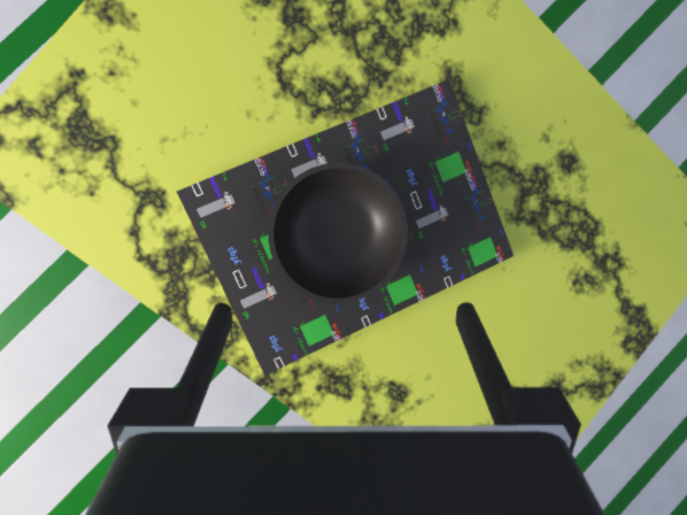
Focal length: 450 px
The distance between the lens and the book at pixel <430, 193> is 10.9 inches.
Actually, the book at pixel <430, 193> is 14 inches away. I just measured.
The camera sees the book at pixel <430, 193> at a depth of 14 inches.
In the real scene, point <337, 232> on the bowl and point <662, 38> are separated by 13.4 inches, point to point.
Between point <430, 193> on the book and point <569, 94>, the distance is 6.2 inches.
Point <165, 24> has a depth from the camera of 12.6 inches.
